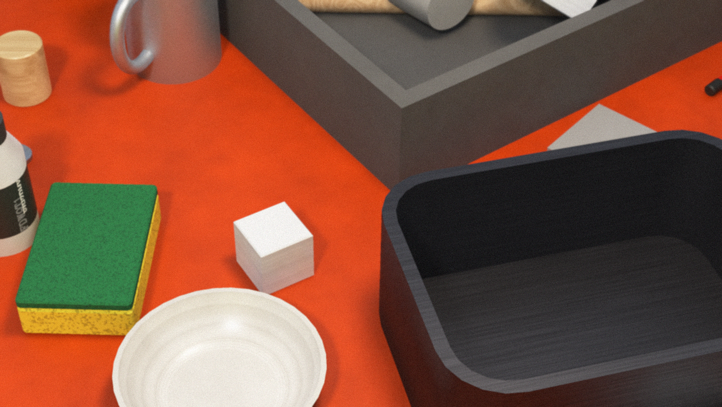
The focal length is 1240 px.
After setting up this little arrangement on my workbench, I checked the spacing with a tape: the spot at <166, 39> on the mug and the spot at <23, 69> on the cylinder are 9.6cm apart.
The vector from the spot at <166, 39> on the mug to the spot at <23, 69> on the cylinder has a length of 9.6cm.
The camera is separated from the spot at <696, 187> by 72.1cm.
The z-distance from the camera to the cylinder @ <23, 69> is 82.3cm.
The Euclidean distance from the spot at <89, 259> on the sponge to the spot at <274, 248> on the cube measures 10.4cm.
